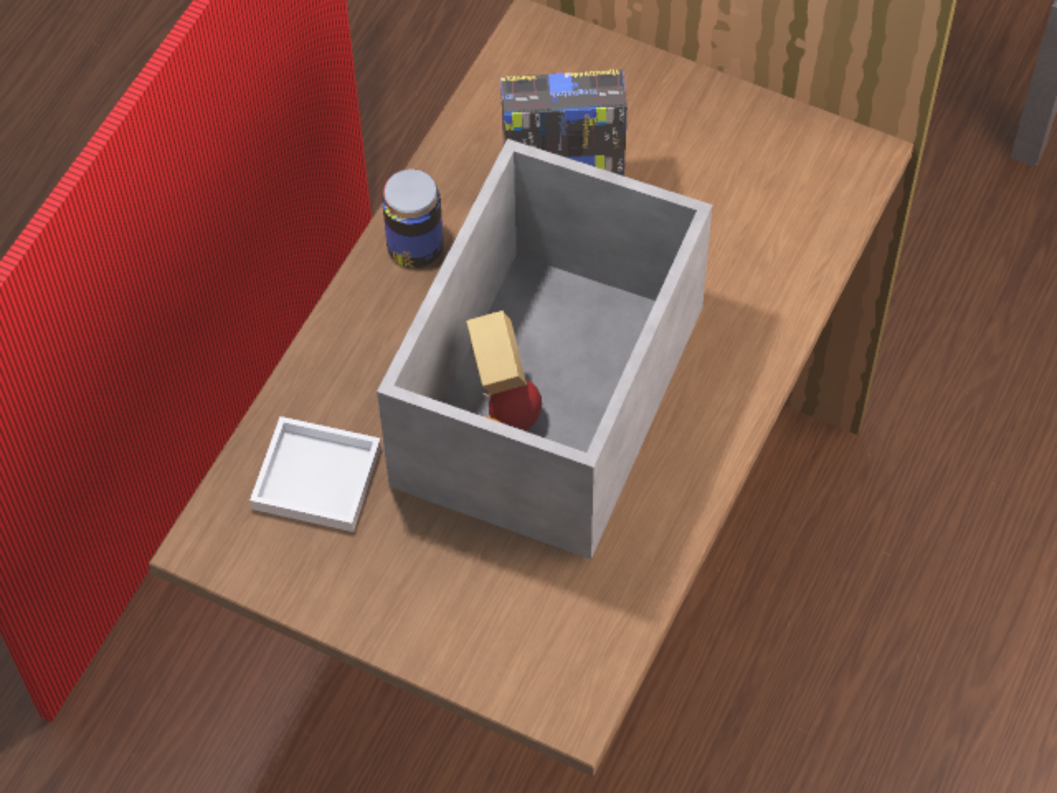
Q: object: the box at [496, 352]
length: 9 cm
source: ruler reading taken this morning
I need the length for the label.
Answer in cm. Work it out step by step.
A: True span = 9.0 cm (as stated)
There's nothing to calculate: the length is 9.0 cm.
